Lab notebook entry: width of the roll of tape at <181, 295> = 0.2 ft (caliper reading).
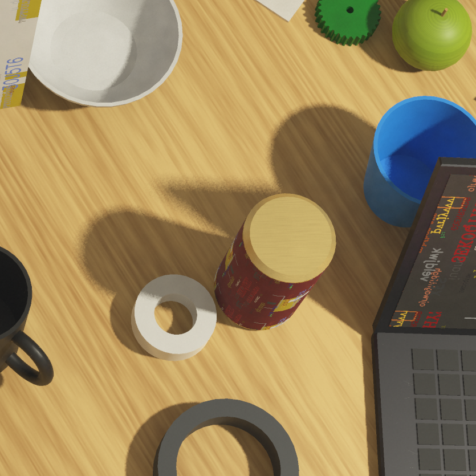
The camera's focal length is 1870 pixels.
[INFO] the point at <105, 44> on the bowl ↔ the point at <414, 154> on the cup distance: 0.8 ft.
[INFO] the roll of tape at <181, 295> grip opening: 0.2 ft.
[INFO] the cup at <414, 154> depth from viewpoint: 4.8 ft.
